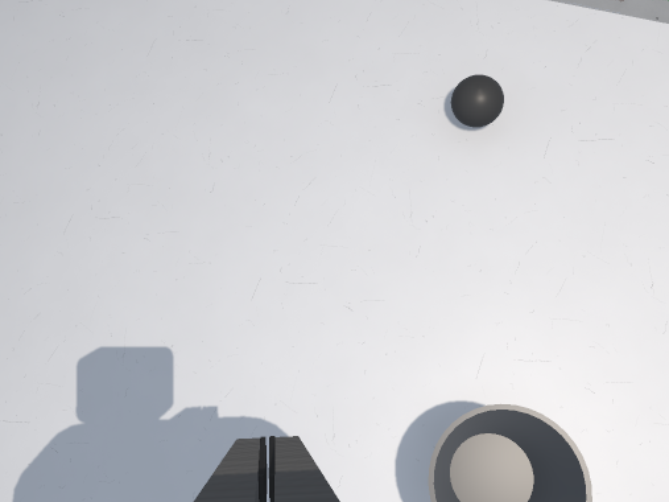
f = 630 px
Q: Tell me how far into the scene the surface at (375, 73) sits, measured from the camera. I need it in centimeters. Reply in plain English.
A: Along the camera's viewing axis, the surface at (375, 73) is 53.3 cm out.
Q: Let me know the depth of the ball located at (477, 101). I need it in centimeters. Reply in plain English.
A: The distance between the lens and the ball located at (477, 101) is 47.4 cm.
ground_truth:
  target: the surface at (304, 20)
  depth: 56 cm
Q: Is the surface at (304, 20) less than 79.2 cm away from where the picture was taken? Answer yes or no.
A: Yes.
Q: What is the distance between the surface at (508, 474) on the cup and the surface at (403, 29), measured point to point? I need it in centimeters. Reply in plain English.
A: The straight-line distance between the surface at (508, 474) on the cup and the surface at (403, 29) is 36.4 cm.
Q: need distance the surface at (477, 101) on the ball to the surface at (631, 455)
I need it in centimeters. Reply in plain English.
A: The vector from the surface at (477, 101) on the ball to the surface at (631, 455) has a length of 26.9 cm.
